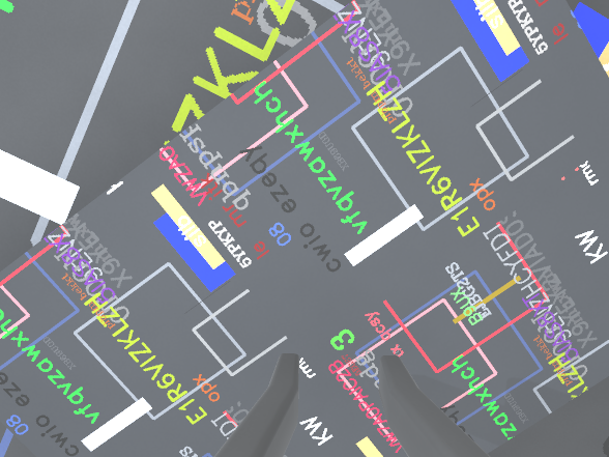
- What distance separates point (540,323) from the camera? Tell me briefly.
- Somewhere near 152 millimetres.
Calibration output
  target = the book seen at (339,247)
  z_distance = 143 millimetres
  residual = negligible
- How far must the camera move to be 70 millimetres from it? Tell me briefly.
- It works out to 73 millimetres.
